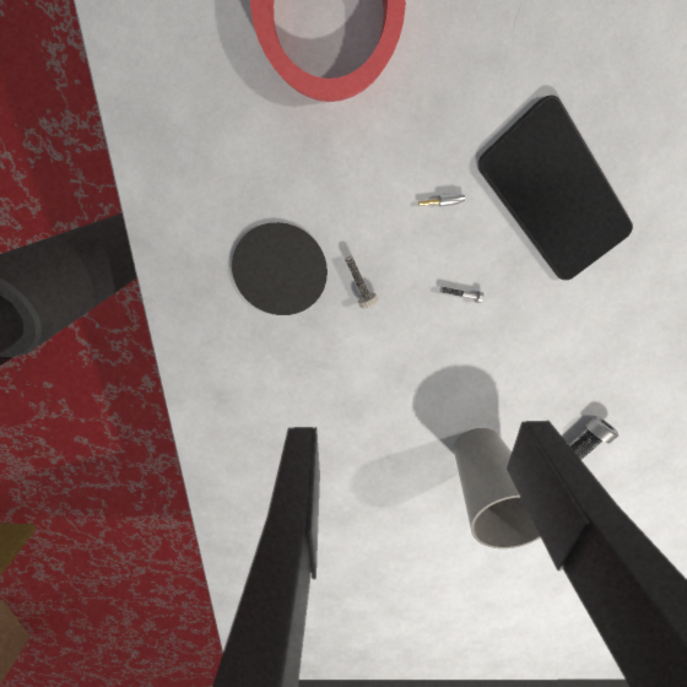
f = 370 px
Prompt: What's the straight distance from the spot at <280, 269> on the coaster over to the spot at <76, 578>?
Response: 2673 mm

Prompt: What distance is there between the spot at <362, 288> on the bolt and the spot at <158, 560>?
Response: 2325 mm

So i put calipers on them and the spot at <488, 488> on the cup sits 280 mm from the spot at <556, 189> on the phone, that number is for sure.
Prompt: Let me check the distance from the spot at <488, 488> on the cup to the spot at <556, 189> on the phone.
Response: 280 mm

